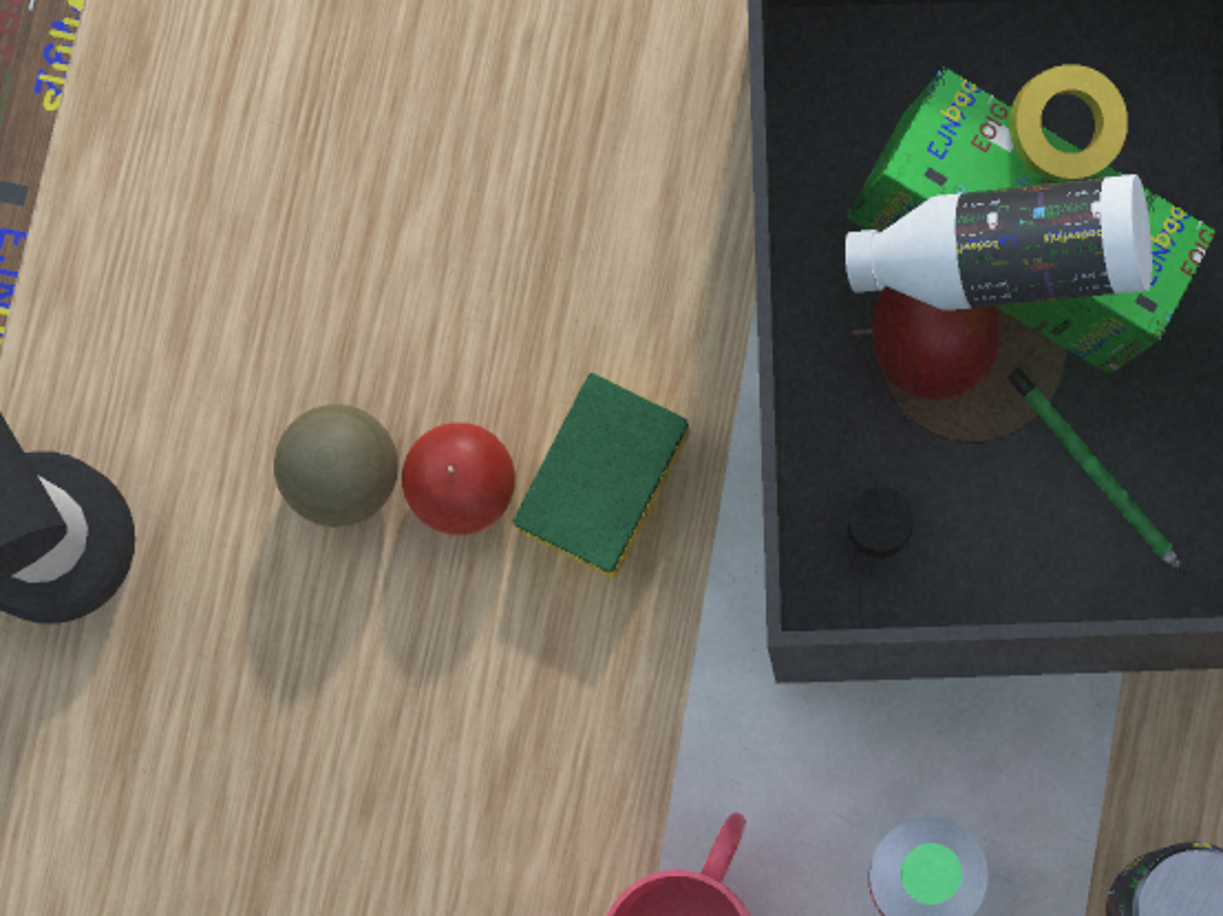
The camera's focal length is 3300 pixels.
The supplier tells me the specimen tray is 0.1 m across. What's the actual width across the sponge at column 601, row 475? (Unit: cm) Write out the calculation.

Distance ≈ 175.6 cm
Endpoints: (551, 449), (653, 501)
Size in pixels = √((653 − 551)² + (501 − 449)²) = 114 px
Real size = distance × size in pixels ÷ focal length = 175.6 × 114 ÷ 3300 = 6.1 cm
